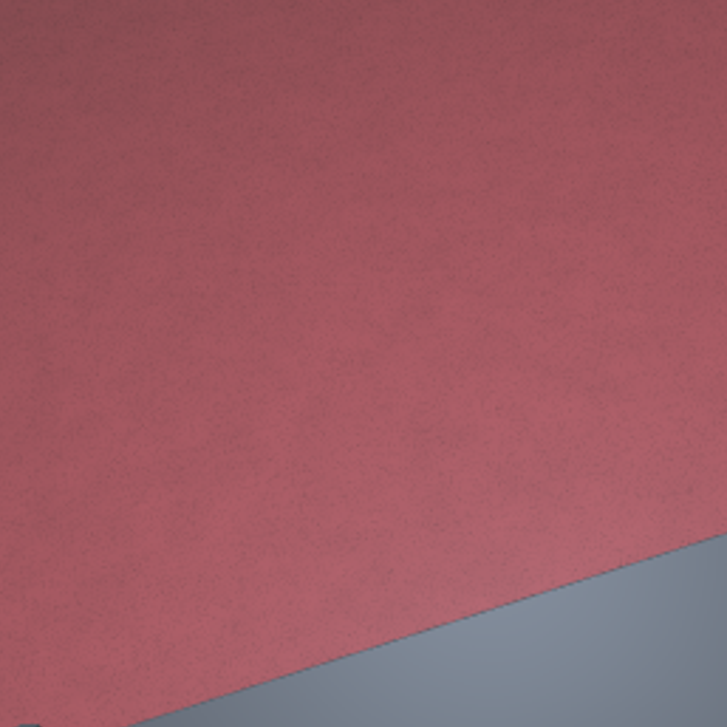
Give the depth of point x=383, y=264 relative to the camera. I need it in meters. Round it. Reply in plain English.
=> In camera coordinates, point x=383, y=264 has a depth of 1.9 m.
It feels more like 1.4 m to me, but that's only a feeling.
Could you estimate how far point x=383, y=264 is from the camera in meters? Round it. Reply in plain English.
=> Measured from the camera, point x=383, y=264 is 1.9 m away.
